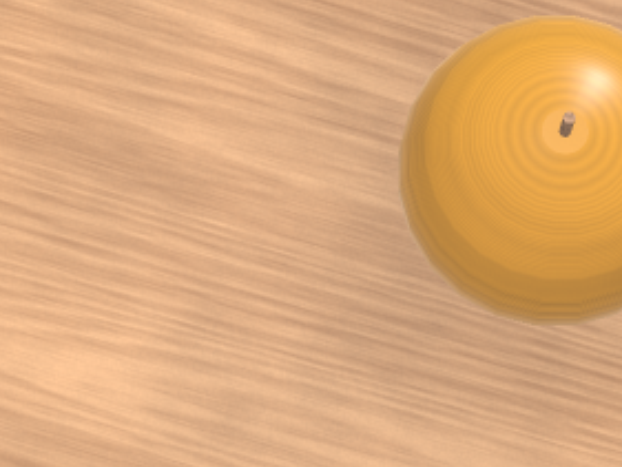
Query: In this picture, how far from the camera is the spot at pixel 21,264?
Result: Roughly 0.751 metres.
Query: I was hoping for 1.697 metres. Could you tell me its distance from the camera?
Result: Roughly 0.751 metres.
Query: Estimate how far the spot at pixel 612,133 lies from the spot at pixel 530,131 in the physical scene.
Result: Roughly 0.017 metres.
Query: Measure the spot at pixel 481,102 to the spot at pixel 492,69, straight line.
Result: Roughly 0.008 metres.
